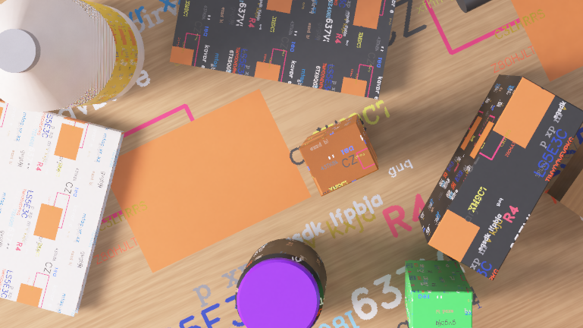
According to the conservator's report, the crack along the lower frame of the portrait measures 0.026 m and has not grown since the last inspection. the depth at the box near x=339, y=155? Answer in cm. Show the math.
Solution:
Physical size ≈ 5.2 cm
Edges: (308, 169), (369, 140)
Apparent size = √((369 - 308)² + (169 - 140)²) = 68 px
Focal length ≈ 1520 px
Depth = focal length · physical size / apparent size = 1520 · 5.2 / 68 = 116.2 cm
